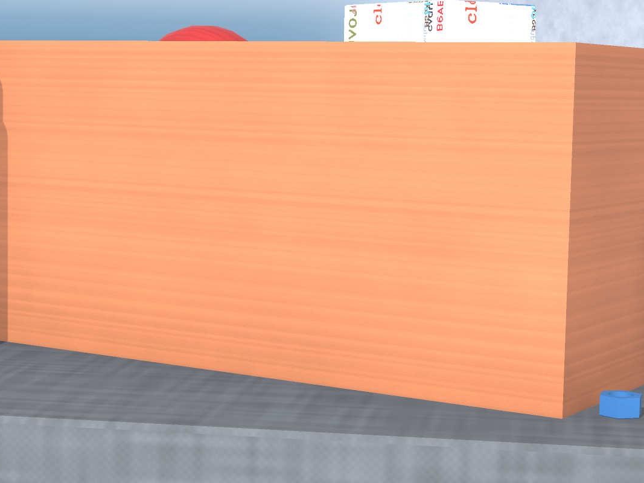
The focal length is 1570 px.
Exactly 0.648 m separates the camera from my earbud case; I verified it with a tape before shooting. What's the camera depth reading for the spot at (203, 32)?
I'd estimate 0.757 m.

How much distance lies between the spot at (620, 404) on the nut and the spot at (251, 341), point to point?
0.138 m or so.

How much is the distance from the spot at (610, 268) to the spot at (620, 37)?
I'd say 5.013 m.

